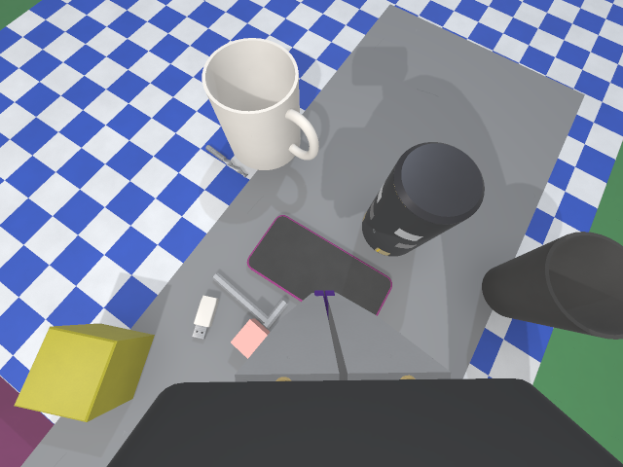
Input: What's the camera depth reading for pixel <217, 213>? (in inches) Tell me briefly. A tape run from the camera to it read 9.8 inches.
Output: 9.8 inches, as you mentioned.
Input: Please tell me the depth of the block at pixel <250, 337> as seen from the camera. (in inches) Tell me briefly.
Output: Depth: 7.8 inches.
